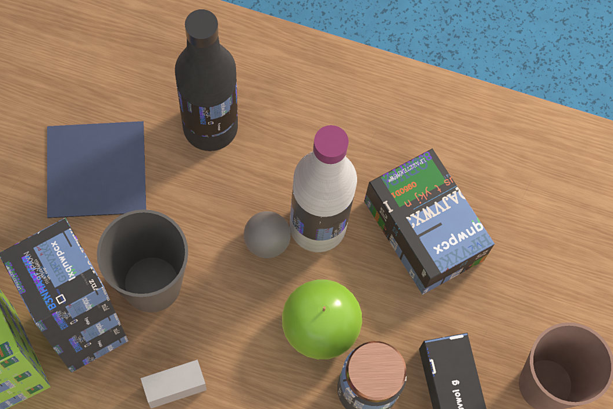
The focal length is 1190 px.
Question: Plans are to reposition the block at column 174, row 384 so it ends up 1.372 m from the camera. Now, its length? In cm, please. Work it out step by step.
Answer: Distance ≈ 117.1 cm
Edges: (145, 393), (202, 374)
Span in the image = √((202 - 145)² + (393 - 374)²) = 60 px
Real span = distance · span in the image / focal length = 117.1 · 60 / 1190 = 5.9 cm
